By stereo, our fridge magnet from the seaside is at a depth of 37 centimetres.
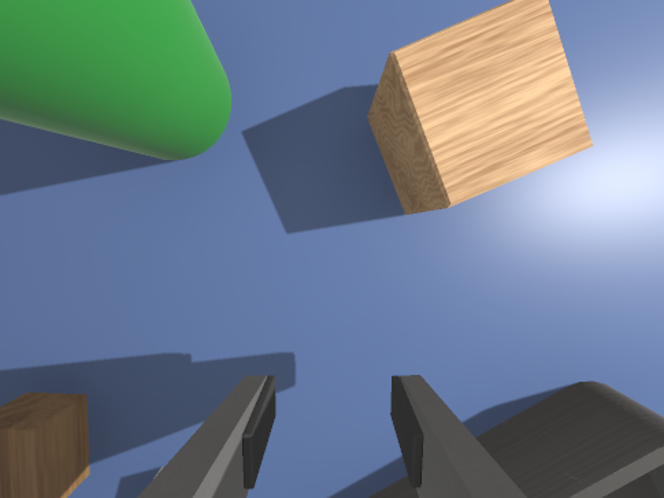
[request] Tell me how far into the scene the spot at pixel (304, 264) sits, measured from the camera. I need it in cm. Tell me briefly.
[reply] The depth of the spot at pixel (304, 264) is 11.9 centimetres.
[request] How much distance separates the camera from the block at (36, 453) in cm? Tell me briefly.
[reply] The camera sees the block at (36, 453) at a depth of 10.2 centimetres.
